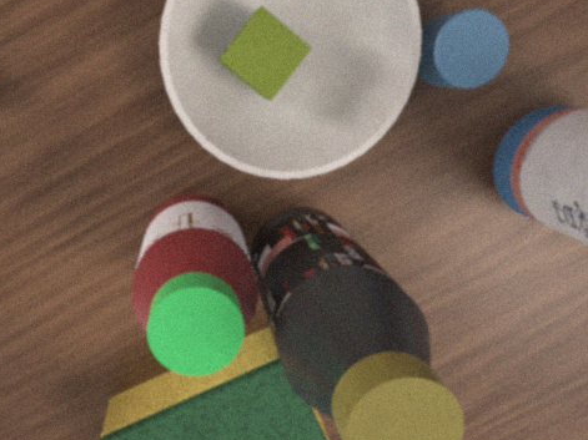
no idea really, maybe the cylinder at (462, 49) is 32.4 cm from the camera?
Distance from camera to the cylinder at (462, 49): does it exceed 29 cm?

No

